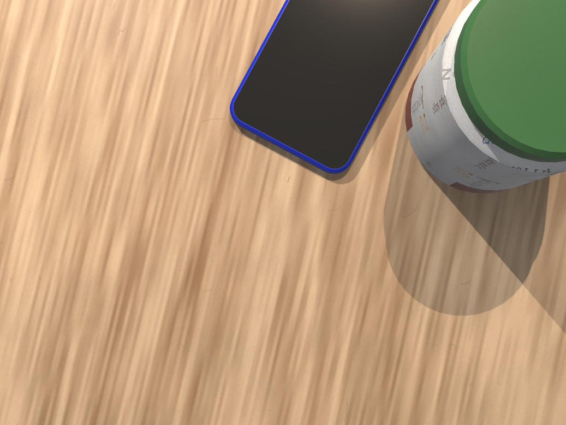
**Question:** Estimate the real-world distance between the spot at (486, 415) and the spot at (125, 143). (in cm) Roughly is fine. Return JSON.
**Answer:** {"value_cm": 24}

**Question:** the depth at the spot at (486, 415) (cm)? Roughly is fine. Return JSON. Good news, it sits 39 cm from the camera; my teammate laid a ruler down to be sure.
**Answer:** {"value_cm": 39}

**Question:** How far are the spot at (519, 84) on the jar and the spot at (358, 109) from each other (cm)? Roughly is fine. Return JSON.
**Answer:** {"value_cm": 12}

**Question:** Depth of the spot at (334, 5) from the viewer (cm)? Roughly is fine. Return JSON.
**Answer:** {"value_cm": 40}

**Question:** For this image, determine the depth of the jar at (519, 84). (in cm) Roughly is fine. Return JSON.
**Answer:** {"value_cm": 28}

